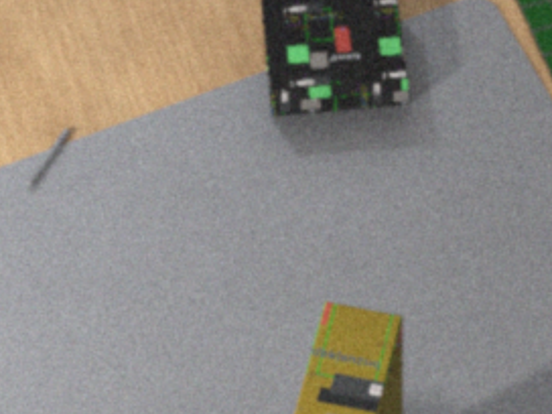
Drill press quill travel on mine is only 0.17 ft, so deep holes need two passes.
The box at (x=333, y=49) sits 5 ft from the camera.
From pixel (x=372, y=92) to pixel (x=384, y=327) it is 1 ft.
